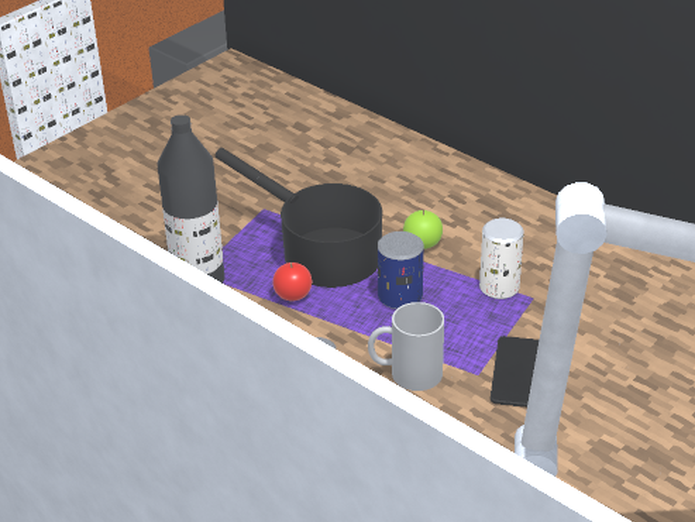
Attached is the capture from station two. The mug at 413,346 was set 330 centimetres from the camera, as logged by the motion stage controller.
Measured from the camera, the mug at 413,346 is 330 centimetres away.
